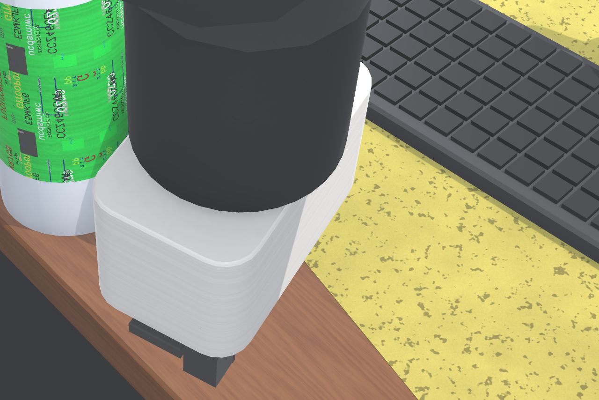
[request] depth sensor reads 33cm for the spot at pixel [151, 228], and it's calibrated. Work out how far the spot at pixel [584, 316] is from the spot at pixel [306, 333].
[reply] 11.8cm
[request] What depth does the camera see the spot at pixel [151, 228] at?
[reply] 33cm
